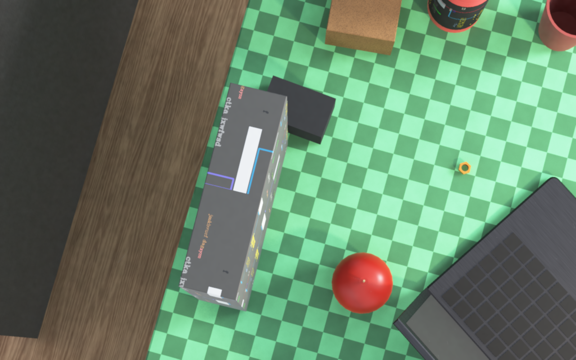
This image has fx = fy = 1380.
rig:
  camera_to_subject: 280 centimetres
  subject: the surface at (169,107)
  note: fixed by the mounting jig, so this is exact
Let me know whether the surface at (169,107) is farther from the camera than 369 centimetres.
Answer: no
